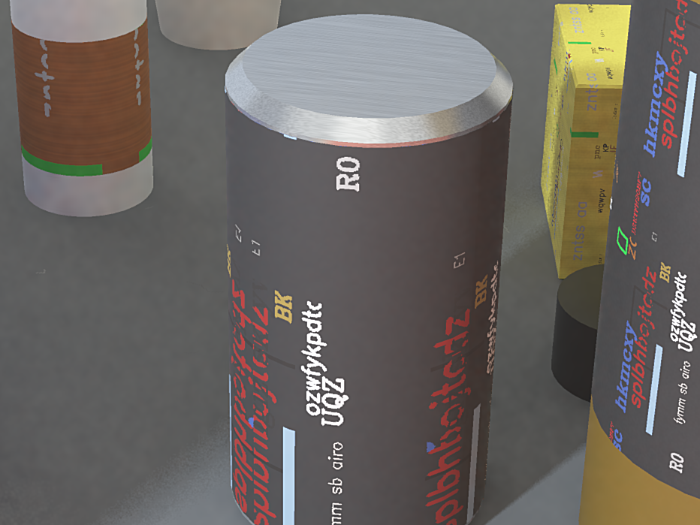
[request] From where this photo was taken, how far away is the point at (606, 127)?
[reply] 55.3 centimetres.
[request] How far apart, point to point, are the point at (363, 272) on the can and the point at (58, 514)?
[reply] It's about 11.7 centimetres.
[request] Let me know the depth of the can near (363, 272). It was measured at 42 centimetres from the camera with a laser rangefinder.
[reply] You said it's 42 centimetres.
